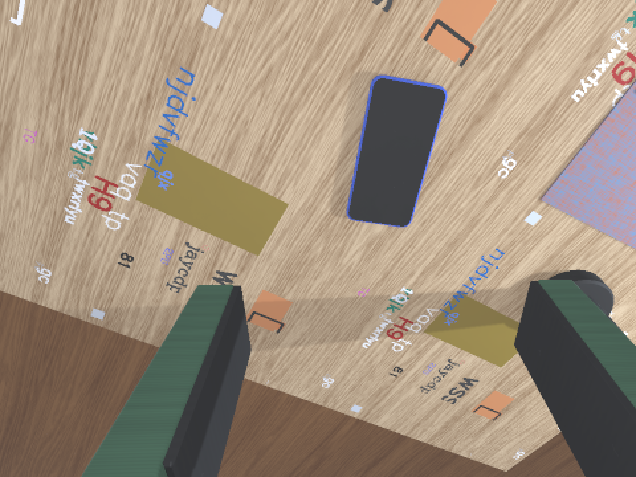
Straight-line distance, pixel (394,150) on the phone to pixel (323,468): 205.3 centimetres.
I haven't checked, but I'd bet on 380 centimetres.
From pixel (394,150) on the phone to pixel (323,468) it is 205.3 centimetres.
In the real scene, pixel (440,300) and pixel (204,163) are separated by 30.1 centimetres, point to point.
